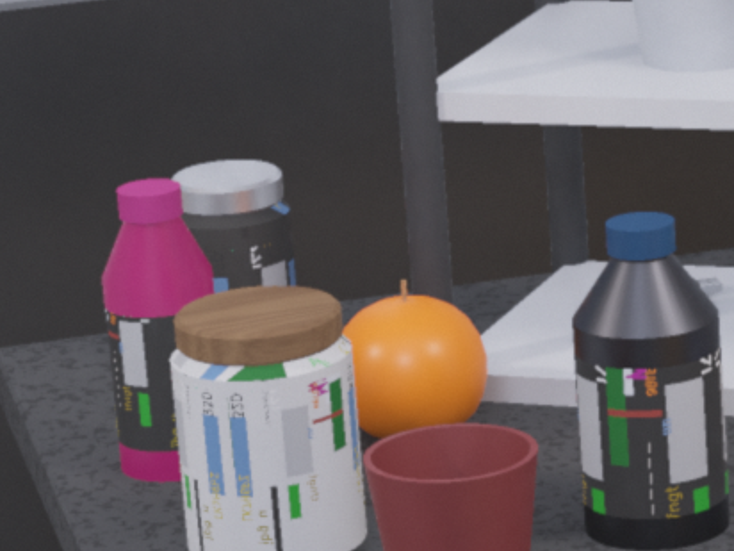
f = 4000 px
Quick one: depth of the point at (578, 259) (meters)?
2.13 m
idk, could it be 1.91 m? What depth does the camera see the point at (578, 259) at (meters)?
2.13 m
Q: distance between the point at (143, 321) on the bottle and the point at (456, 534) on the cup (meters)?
0.29 m
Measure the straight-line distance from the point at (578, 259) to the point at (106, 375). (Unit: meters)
0.26 m
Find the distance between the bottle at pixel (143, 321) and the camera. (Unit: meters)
1.87 m
